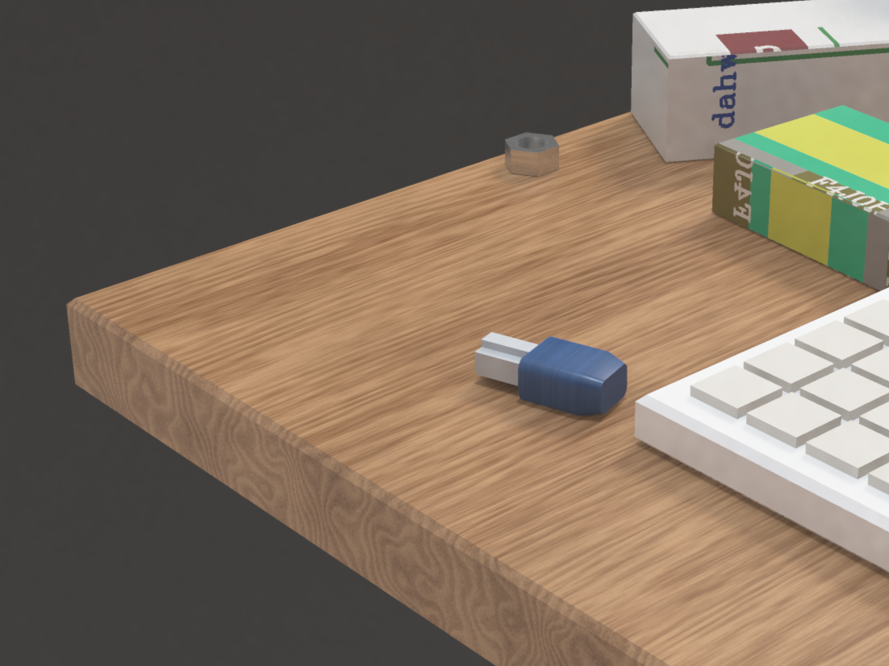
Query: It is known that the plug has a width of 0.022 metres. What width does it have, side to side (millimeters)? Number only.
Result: 22
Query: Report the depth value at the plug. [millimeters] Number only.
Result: 629
